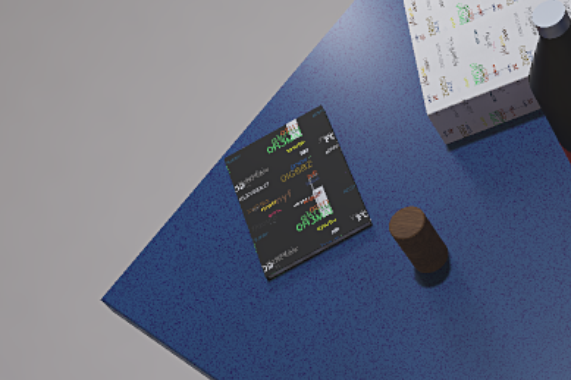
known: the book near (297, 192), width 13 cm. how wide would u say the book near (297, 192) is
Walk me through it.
Physical span ≈ 13.0 cm (your figure)
So the width is 13.0 cm.
